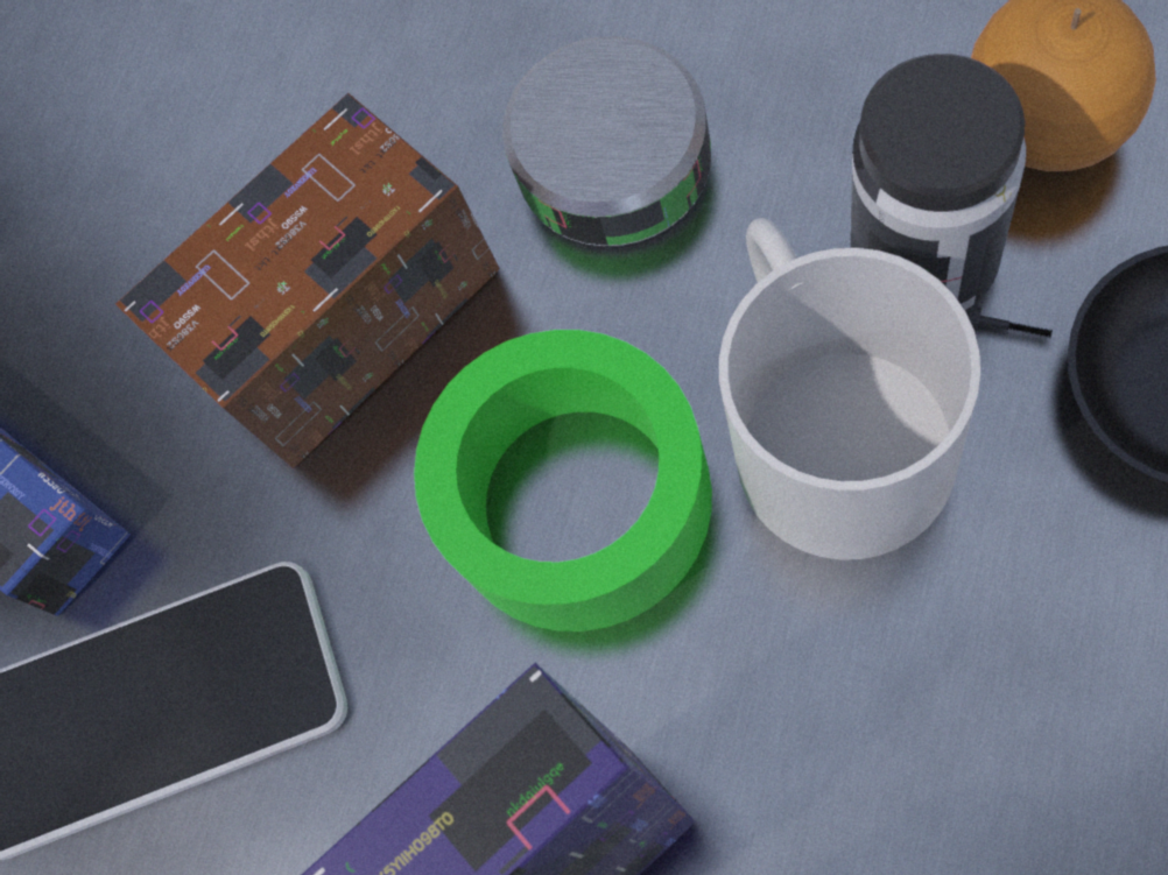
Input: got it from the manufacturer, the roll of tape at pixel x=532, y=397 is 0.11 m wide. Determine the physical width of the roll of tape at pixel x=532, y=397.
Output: 0.11 m
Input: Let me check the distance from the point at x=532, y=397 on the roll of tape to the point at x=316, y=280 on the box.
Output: about 0.088 m
